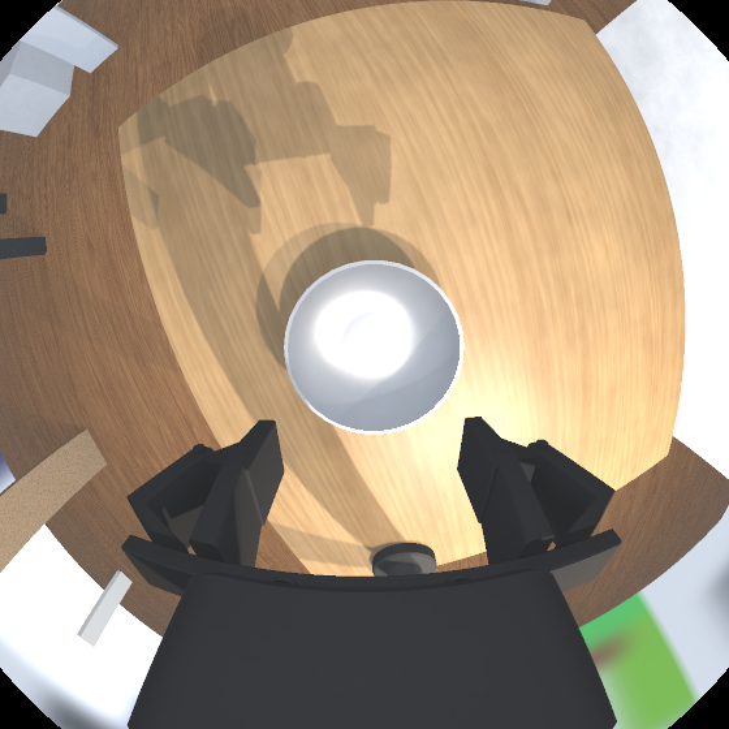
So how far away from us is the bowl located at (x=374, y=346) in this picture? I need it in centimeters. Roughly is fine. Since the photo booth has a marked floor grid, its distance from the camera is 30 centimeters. 30 centimeters
